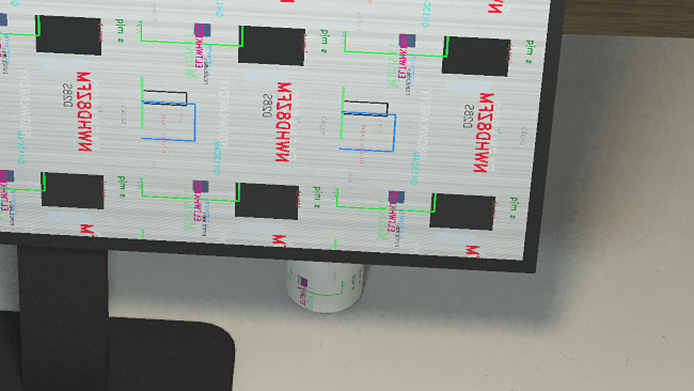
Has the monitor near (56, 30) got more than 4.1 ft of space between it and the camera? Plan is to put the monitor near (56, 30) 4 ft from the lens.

Yes

